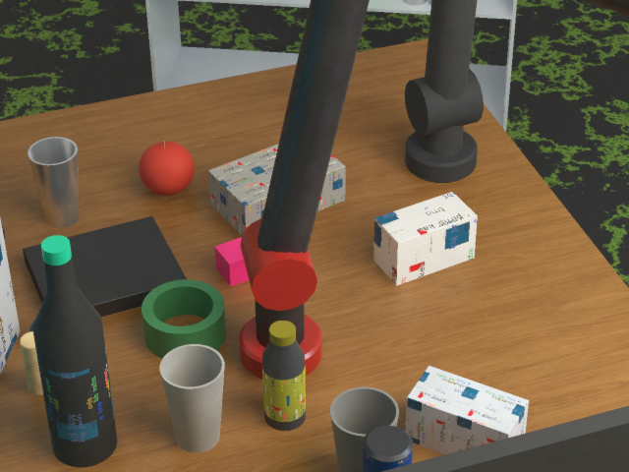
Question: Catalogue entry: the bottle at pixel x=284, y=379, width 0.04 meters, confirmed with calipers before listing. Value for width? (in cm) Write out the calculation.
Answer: True size = 4.0 cm (given)
No estimate is needed, so the answer is 4.0 cm.
